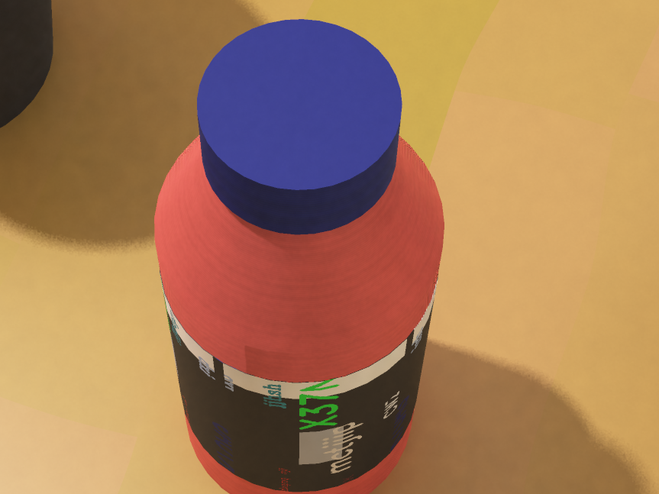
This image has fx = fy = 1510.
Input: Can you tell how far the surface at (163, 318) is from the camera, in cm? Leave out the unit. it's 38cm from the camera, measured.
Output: 38
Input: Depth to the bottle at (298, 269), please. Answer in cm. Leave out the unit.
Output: 26.4
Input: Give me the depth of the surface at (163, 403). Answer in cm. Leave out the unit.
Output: 36.9
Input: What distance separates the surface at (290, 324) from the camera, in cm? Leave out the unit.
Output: 27.1
